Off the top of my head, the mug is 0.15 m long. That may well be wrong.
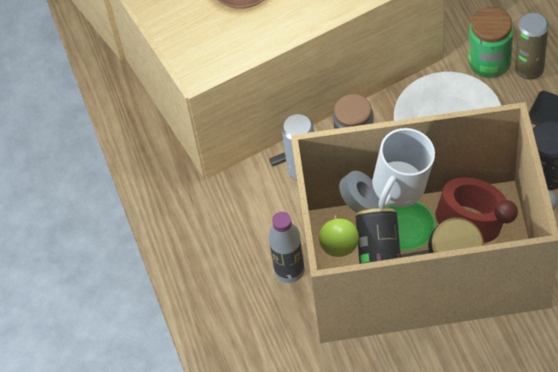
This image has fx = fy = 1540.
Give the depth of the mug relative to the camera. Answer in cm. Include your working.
Physical size ≈ 12.5 cm
Endpoints: (394, 205), (413, 129)
Size in pixels = sqrt((413 - 394)^2 + (205 - 129)^2) = 78 px
Distance from the camera = focal length * physical size / size in pixels = 1540 * 12.5 / 78 = 246.8 cm
